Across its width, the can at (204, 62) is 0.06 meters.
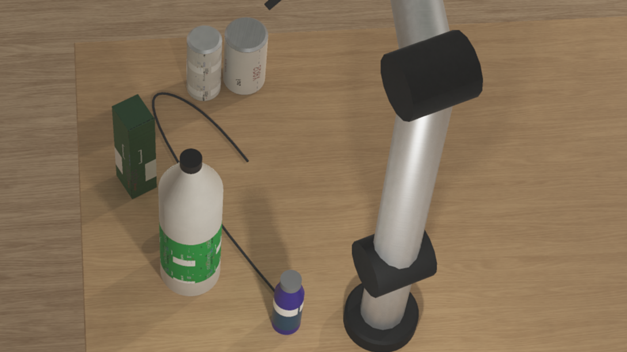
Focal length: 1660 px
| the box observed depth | 2.74 meters |
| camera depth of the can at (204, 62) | 2.87 meters |
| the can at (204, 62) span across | 0.06 meters |
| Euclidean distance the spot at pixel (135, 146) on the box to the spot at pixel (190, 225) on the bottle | 0.23 meters |
